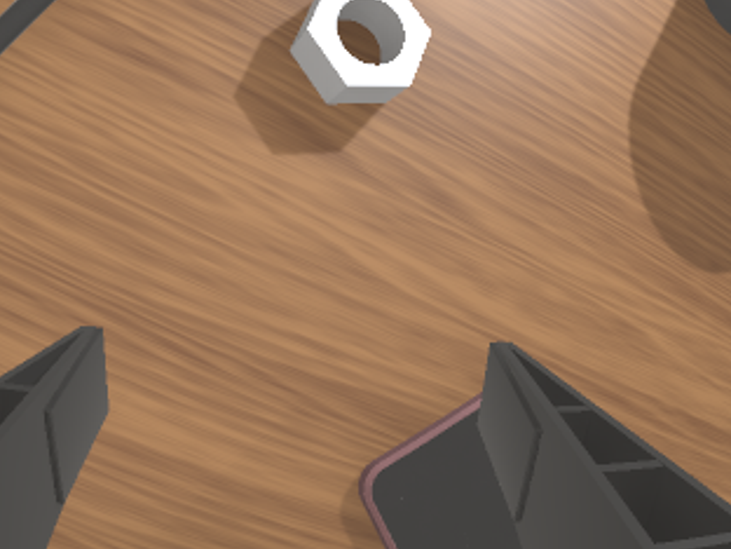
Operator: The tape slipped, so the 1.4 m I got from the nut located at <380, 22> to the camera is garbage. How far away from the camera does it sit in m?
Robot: Approximately 0.24 m.
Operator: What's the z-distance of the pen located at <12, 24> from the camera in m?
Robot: Roughly 0.19 m.
